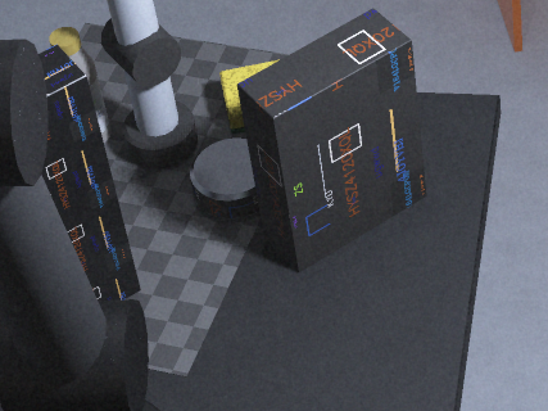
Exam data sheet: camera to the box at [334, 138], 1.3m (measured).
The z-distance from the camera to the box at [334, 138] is 1.3m.
